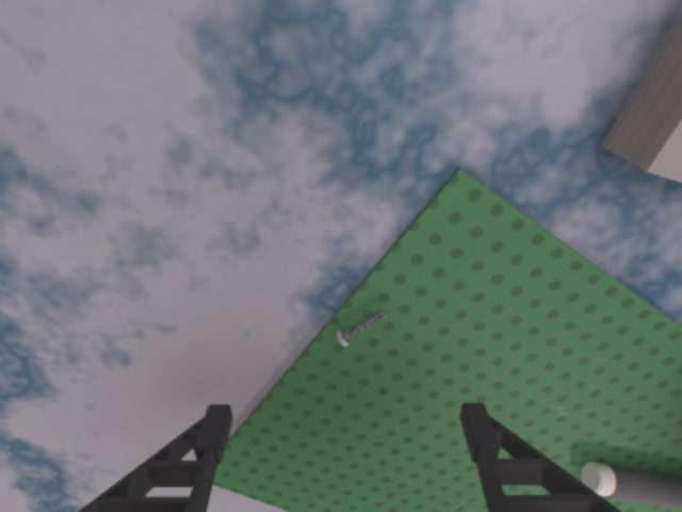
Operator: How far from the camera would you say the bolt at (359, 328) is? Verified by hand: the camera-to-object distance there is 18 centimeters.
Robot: 18 centimeters.
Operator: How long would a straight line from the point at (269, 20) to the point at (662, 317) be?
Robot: 19.1 centimeters.
